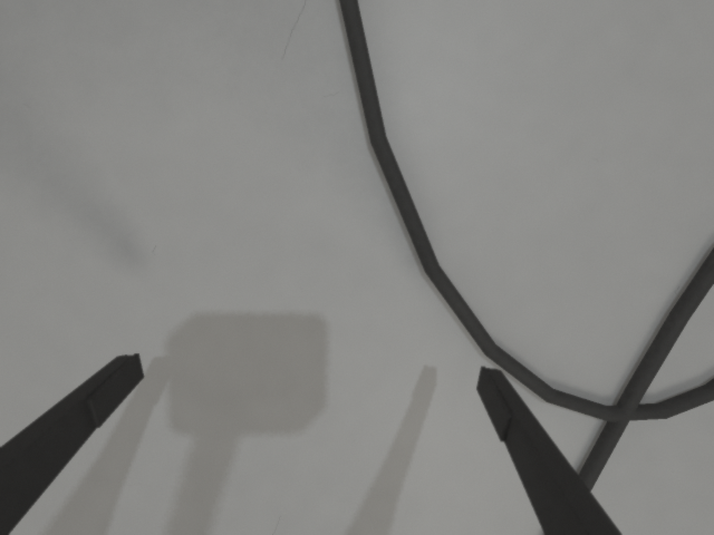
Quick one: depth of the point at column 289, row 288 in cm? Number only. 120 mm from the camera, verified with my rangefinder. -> 12
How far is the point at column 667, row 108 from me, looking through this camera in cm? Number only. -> 11.6
